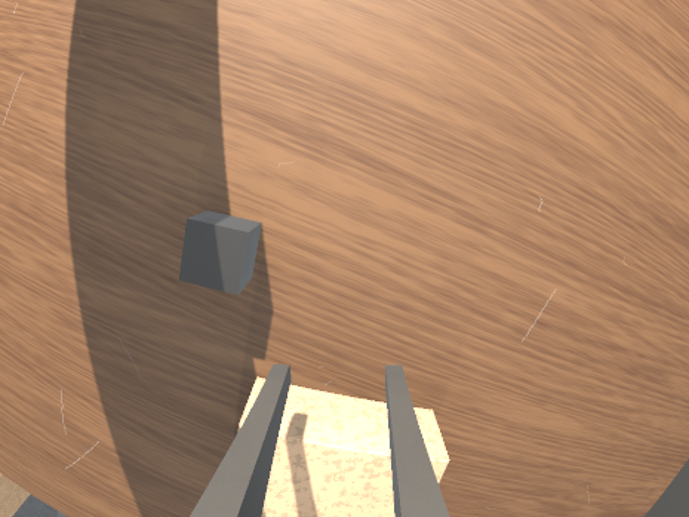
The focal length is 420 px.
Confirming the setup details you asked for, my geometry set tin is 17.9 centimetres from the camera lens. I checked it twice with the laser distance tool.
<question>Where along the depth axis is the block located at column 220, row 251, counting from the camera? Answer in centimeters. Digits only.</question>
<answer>16.3</answer>
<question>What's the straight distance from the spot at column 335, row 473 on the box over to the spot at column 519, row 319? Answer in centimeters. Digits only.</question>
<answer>11.7</answer>
